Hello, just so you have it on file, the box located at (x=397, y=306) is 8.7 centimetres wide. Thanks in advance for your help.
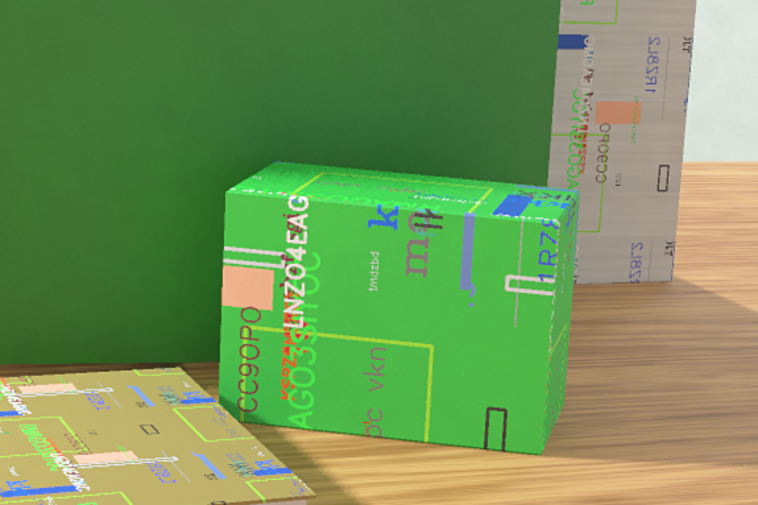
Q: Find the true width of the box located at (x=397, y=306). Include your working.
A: Actual size ≈ 8.7 cm, as given
There's nothing to calculate: the width is 8.7 cm.
